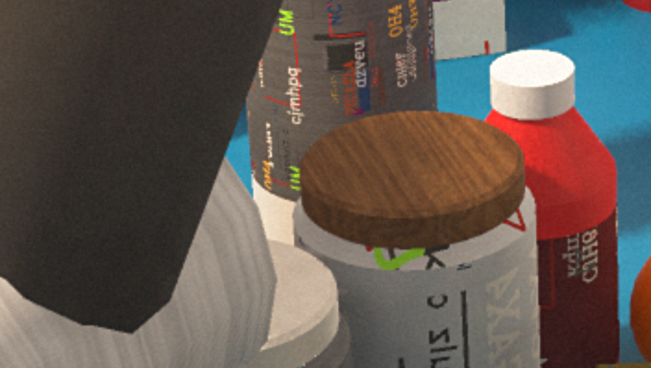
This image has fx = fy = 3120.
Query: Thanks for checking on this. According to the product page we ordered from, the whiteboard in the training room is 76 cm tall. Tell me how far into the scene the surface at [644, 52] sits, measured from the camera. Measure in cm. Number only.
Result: 142.3
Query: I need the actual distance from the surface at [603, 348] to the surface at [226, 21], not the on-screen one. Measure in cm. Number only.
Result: 43.2
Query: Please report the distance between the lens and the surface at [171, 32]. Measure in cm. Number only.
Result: 73.8
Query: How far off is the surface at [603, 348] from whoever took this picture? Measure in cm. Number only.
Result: 114.4
